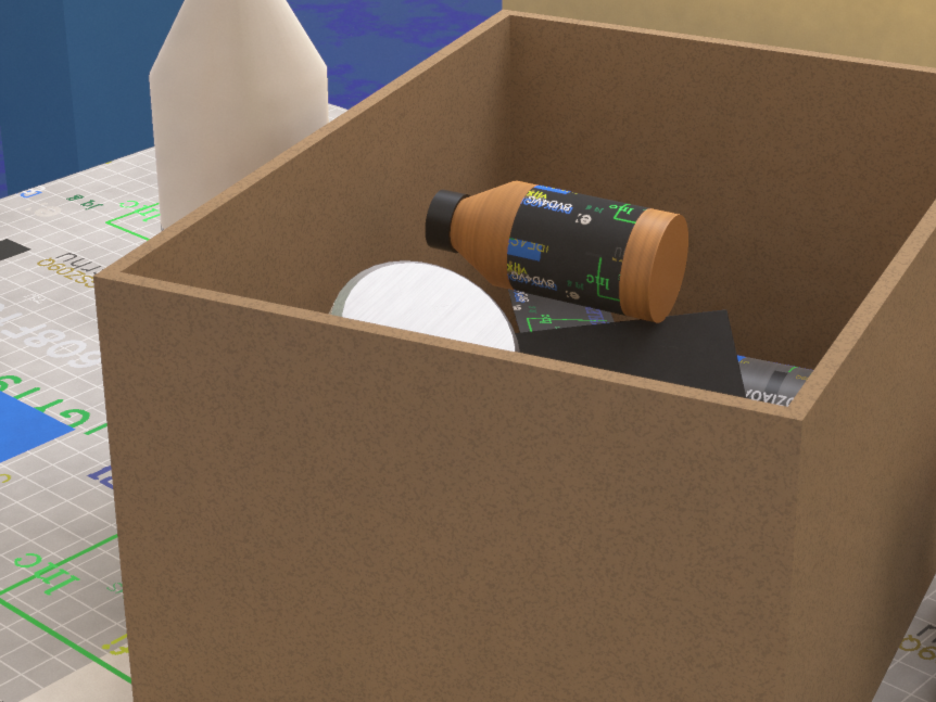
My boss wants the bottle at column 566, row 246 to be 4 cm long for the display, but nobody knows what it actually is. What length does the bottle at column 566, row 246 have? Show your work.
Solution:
Distance from the camera: about 102.4 cm
Edges: (427, 216), (683, 271)
Size in the image = sqrt((683 - 427)^2 + (271 - 216)^2) = 262 px
Focal length: about 2090 px
Actual size = distance from the camera * size in the image / focal length = 102.4 * 262 / 2090 = 12.8 cm
